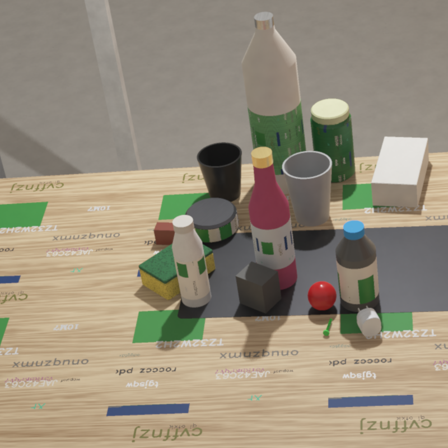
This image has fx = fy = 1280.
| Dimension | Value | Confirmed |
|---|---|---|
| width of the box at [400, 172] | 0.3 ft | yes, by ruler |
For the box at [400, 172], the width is 0.3 ft.
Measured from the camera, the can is 7.5 ft away.
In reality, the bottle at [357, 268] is 0.2 ft wide.
